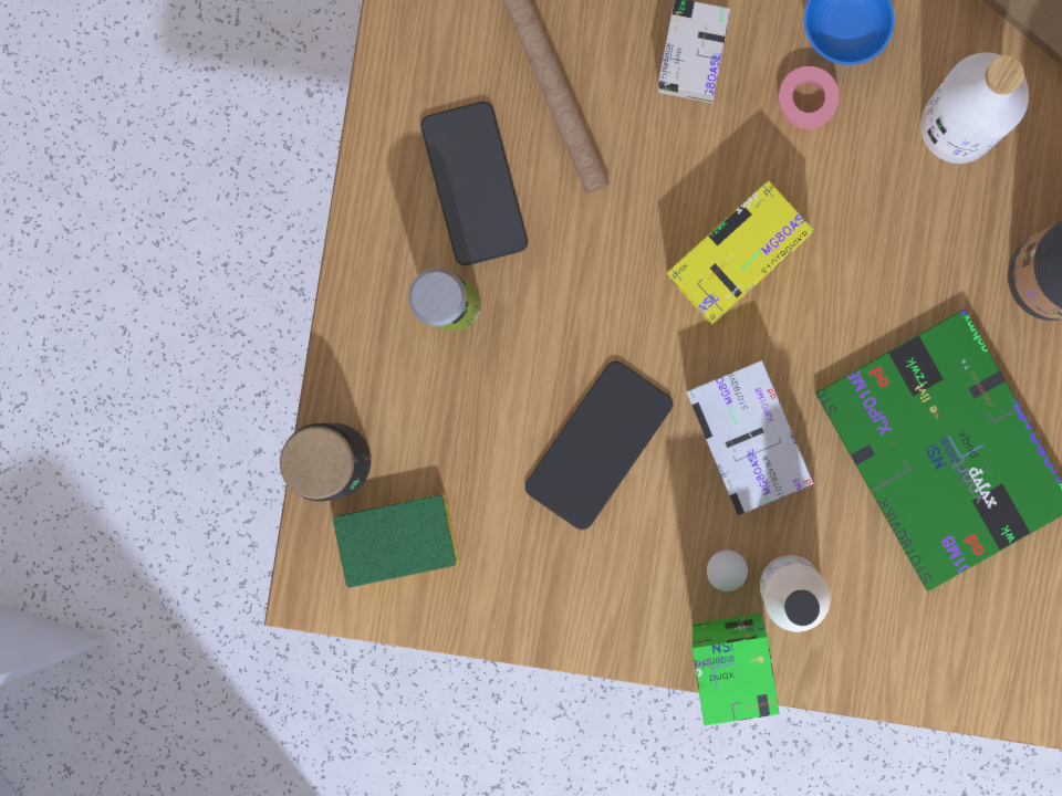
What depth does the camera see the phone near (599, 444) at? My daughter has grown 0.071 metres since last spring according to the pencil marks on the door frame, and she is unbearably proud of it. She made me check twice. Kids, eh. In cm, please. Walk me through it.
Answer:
Physical size: about 7.5 cm
Endpoints: (566, 423), (630, 467)
Apparent size = sqrt((630 - 566)^2 + (467 - 423)^2) = 78 px
Focal length: about 2030 px
Depth = focal length * physical size / apparent size = 2030 * 7.5 / 78 = 195.2 cm
